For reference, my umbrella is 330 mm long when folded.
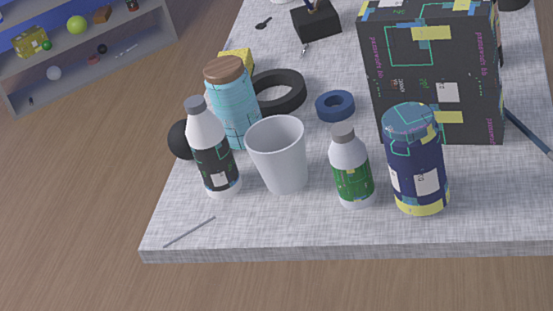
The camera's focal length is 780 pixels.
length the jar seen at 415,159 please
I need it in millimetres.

146

